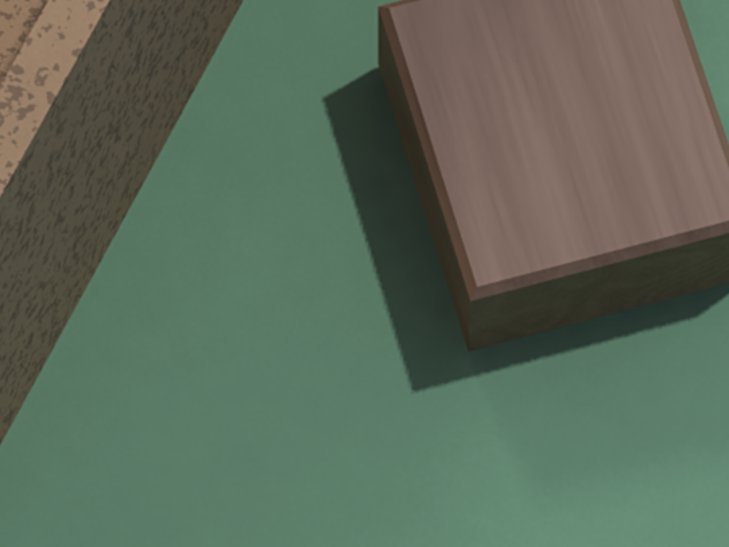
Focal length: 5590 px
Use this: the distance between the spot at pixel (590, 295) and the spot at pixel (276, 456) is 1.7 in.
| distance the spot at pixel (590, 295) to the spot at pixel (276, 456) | 1.7 in |
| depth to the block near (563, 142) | 26.8 in |
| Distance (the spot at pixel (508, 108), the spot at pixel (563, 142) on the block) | 0.3 in |
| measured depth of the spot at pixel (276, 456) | 27 in |
